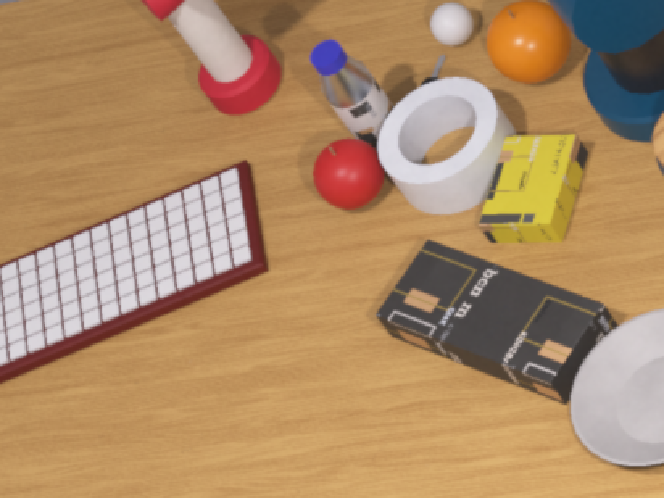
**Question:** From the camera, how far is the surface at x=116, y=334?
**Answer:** 11.5 feet.

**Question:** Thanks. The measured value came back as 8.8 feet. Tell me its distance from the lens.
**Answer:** 8.8 feet.

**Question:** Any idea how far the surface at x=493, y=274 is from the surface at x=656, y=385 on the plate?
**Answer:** 0.5 feet.

